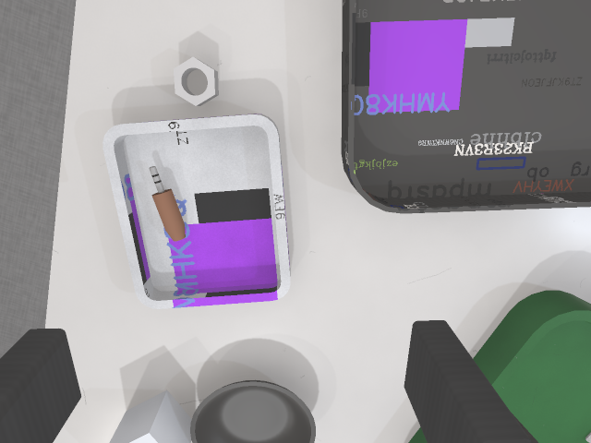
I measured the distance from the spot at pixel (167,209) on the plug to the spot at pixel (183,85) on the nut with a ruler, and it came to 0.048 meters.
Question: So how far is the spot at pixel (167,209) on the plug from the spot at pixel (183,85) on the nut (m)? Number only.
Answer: 0.048

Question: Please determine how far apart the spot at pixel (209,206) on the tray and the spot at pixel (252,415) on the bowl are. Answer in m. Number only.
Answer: 0.112

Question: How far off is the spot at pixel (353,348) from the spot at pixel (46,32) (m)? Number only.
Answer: 0.796

